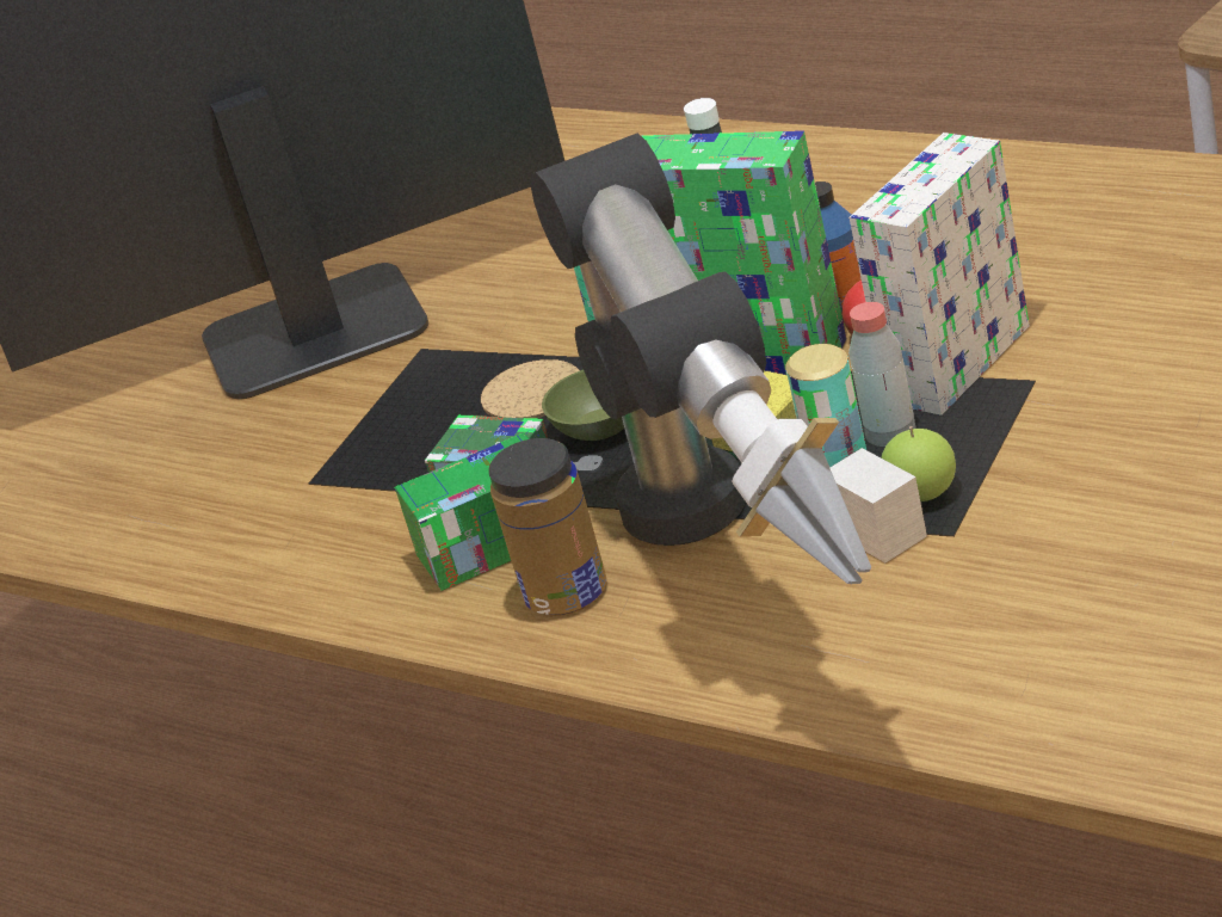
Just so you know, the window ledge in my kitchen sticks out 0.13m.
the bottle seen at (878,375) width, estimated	0.04m
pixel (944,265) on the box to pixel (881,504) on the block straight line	0.26m
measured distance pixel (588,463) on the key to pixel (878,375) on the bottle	0.29m
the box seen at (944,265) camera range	2.3m
